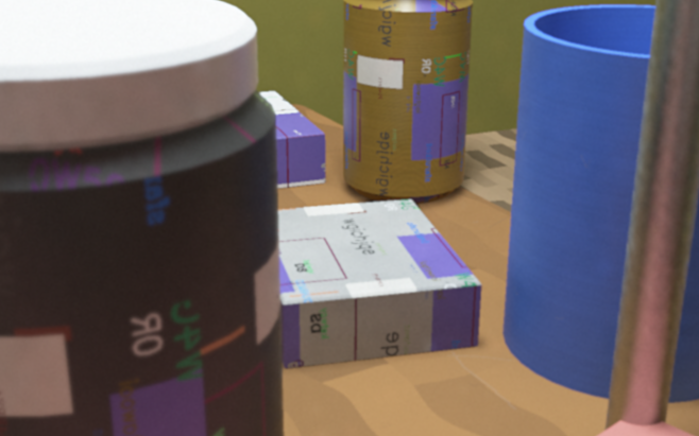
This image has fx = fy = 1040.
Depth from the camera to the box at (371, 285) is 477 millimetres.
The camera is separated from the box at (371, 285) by 477 millimetres.
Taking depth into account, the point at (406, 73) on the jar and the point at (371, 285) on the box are 200 millimetres apart.
